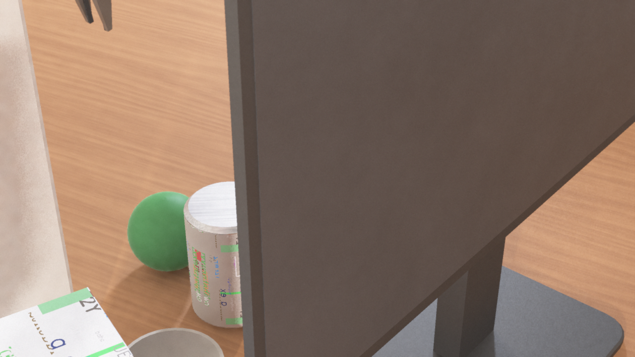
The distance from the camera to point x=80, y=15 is 141.3 centimeters.
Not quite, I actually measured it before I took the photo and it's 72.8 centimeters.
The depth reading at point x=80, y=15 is 72.8 centimeters.
